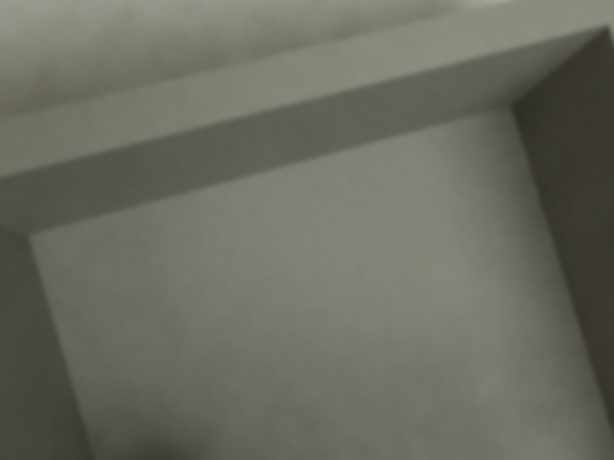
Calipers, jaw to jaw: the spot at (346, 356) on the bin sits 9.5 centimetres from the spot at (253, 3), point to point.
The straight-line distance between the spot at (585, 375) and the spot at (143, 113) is 13.5 centimetres.
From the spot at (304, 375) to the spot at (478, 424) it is 4.7 centimetres.
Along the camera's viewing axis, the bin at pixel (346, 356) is 21.3 centimetres out.
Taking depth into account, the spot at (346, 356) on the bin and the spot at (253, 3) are 9.5 centimetres apart.
